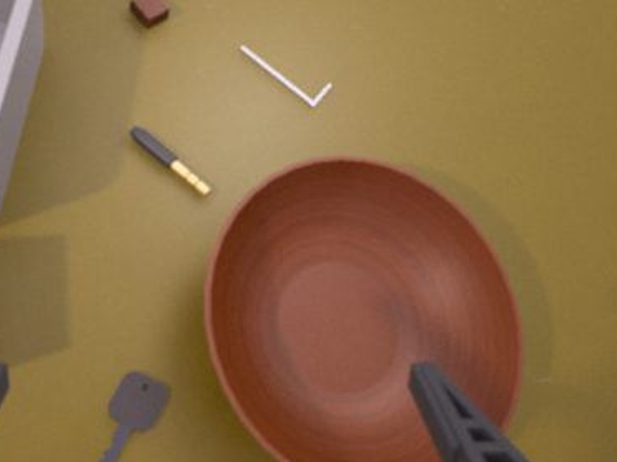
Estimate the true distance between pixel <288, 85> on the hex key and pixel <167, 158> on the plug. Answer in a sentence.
Between pixel <288, 85> on the hex key and pixel <167, 158> on the plug, the distance is 11.2cm.
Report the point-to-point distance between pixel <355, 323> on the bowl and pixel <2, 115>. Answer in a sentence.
The distance from pixel <355, 323> on the bowl to pixel <2, 115> is 23.7cm.
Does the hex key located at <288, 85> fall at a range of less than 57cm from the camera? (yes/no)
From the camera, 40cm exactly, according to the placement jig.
yes
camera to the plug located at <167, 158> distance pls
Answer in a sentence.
The plug located at <167, 158> has a depth from the camera of 34.6cm.
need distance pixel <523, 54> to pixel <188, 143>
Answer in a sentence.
Pixel <523, 54> and pixel <188, 143> are 28.5cm apart.
